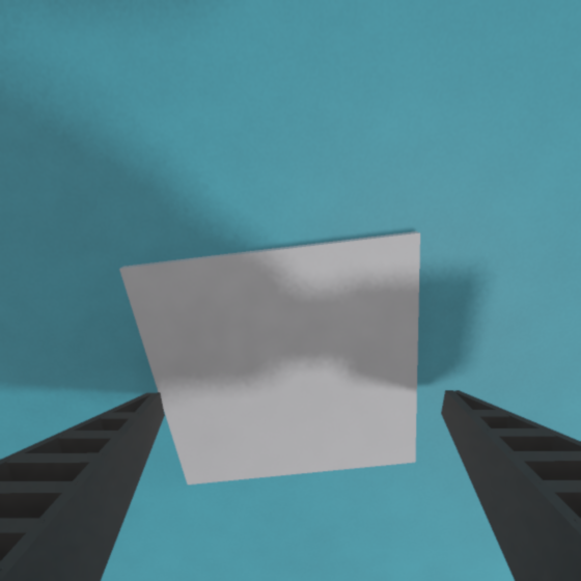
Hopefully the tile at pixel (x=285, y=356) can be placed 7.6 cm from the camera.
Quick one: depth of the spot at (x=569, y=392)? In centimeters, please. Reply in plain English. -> Its depth is about 10.1 cm.
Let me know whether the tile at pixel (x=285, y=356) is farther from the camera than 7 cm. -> Yes.
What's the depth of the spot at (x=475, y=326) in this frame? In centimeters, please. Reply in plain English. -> Approximately 9.2 cm.
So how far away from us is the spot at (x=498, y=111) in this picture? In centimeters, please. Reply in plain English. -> Close to 7.3 cm.
